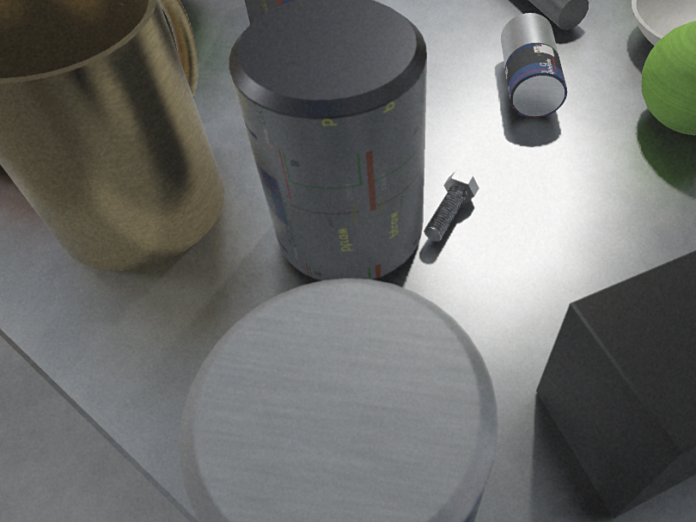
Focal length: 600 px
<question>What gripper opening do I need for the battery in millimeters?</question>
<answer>31 mm</answer>
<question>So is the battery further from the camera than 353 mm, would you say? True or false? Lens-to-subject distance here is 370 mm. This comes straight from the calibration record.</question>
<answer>true</answer>
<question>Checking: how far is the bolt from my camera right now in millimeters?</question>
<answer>331 mm</answer>
